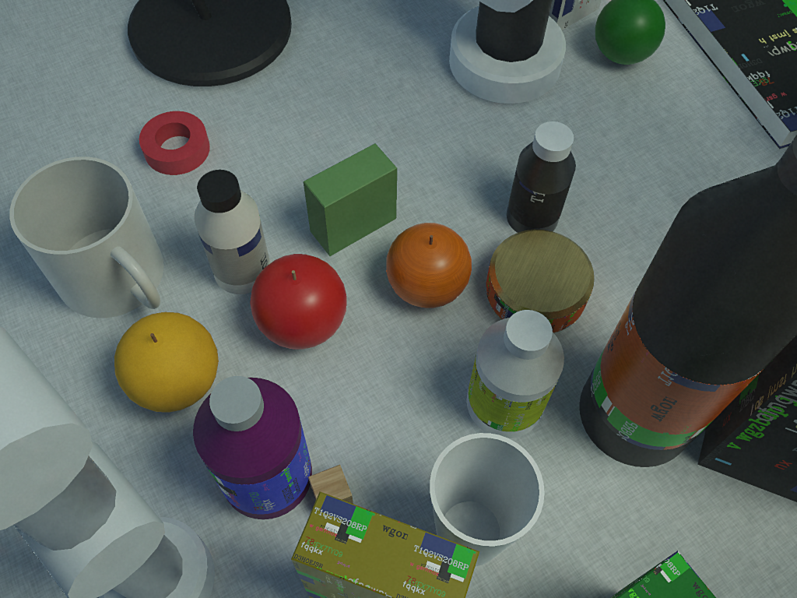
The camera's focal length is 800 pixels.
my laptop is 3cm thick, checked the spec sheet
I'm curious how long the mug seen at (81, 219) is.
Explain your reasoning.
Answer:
Depth ≈ 63.6 cm
Edges: (52, 163), (120, 314)
Apparent size = √((120 - 52)² + (314 - 163)²) = 166 px
Actual size = depth × apparent size / focal length = 63.6 × 166 / 800 = 13.2 cm
